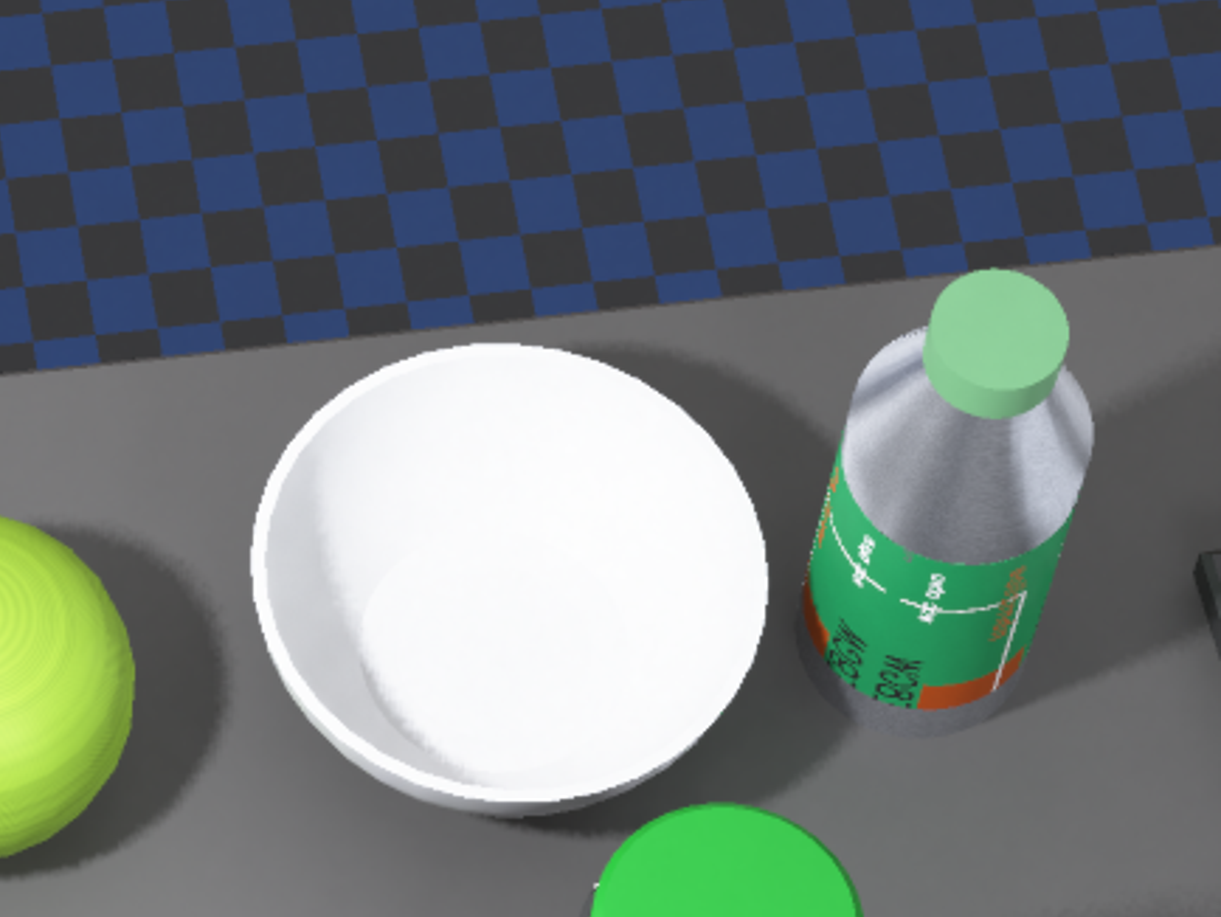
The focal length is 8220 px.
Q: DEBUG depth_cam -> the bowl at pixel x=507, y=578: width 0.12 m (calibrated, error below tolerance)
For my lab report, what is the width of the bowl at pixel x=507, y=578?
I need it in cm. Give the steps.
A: Physical span ≈ 12.0 cm (given)
So the width is 12.0 cm.
